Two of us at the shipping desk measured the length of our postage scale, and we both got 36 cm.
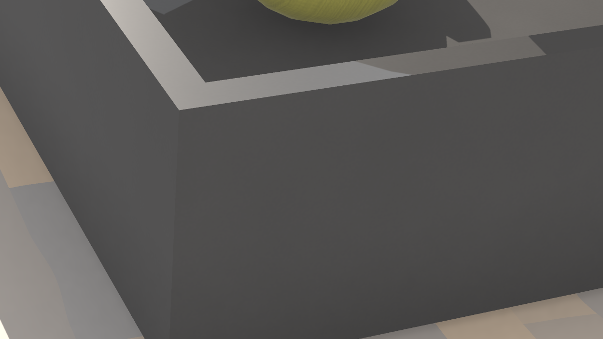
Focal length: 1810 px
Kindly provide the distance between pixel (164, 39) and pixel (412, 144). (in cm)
6.4

